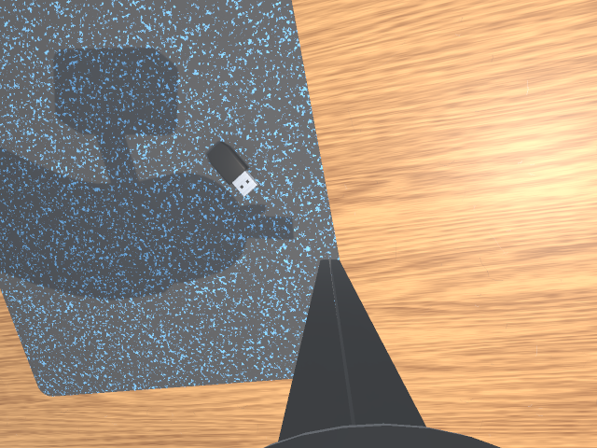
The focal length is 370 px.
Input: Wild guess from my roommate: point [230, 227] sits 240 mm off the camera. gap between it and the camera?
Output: approx. 254 mm
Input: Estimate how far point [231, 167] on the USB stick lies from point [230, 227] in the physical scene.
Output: approx. 42 mm
